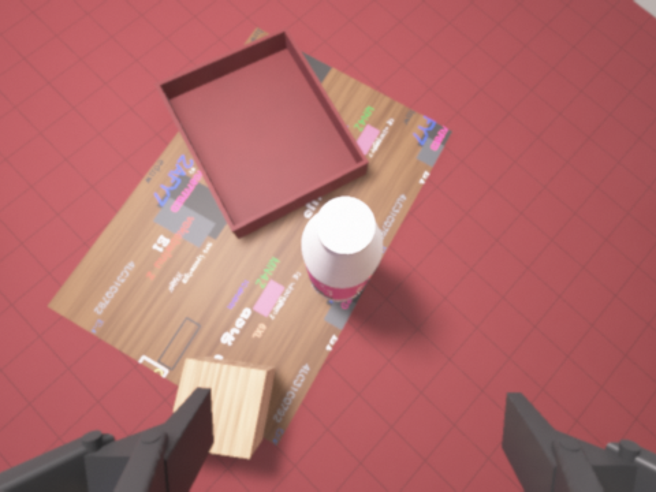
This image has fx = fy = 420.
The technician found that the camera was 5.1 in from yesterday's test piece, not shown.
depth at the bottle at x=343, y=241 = 8.4 in
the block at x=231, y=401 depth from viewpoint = 11 in
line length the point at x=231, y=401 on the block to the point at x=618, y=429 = 12 in
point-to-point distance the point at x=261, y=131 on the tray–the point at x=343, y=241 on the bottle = 8.1 in
